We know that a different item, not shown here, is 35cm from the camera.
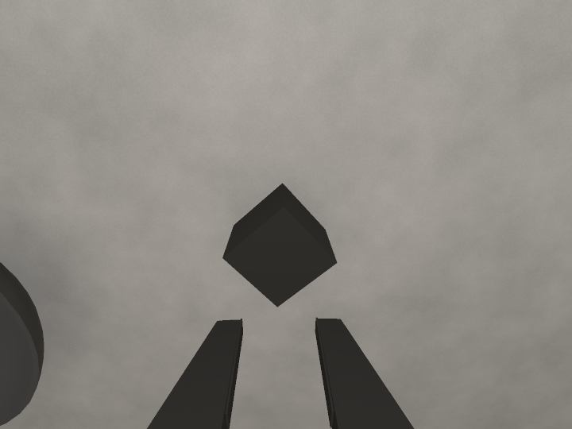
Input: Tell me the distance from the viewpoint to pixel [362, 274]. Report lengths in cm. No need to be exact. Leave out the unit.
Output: 20
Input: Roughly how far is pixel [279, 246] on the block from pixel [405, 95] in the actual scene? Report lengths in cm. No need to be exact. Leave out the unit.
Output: 11
